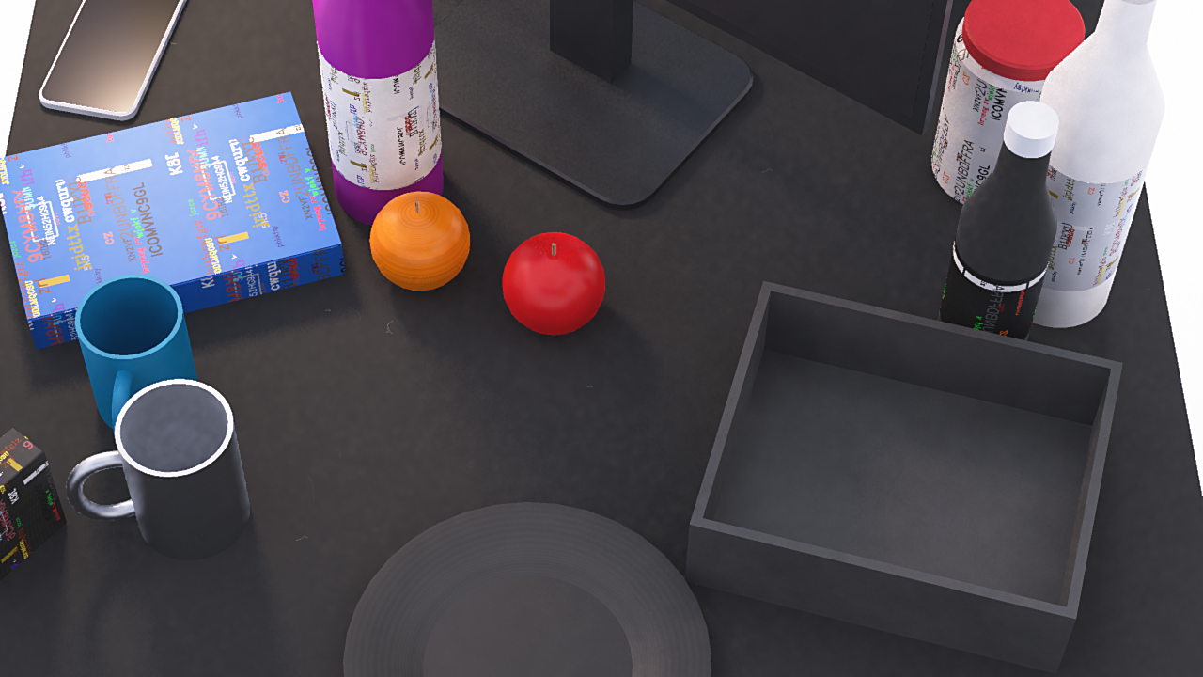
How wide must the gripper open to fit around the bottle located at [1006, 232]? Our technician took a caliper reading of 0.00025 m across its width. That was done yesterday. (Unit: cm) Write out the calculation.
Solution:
0.00025 m can't be right, so I'll go by the picture.
Depth ≈ 144.5 cm
Endpoints: (963, 205), (1056, 227)
Size in pixels = √((1056 − 963)² + (227 − 205)²) = 96 px
Focal length ≈ 2350 px
Real size = depth × size in pixels / focal length = 144.5 × 96 / 2350 = 5.9 cm
